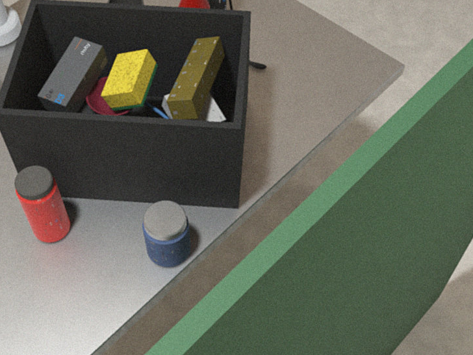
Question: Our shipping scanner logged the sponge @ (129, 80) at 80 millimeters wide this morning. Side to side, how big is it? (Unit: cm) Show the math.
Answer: Physical span = 8.0 cm (as stated)
So the width is 8.0 cm.
